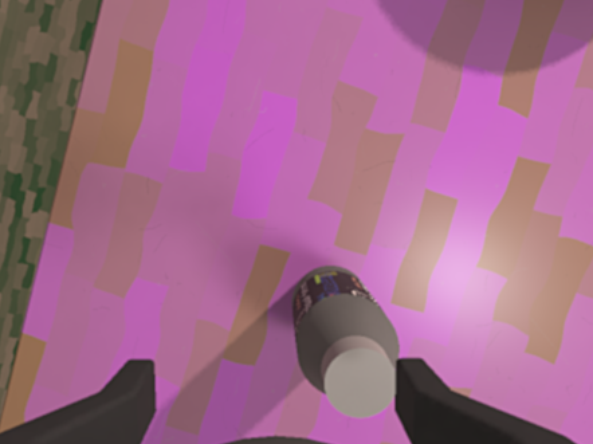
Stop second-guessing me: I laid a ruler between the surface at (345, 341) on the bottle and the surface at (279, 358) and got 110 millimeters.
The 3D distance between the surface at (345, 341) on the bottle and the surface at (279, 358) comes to 110 millimeters.
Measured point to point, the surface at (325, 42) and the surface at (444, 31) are 72 millimeters apart.
